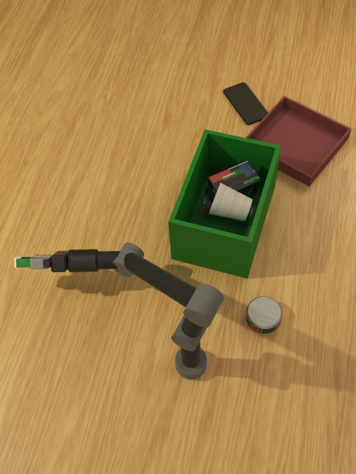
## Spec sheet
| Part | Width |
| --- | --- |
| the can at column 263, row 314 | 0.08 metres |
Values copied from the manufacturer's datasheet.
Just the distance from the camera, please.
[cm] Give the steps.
True span ≈ 8.0 cm (given)
Opposite edges: (246, 311), (281, 318)
Span in the image = √((281 - 246)² + (318 - 311)²) = 36 px
Focal length ≈ 640 px
Distance = focal length × true span / span in the image = 640 × 8.0 / 36 = 142.2 cm
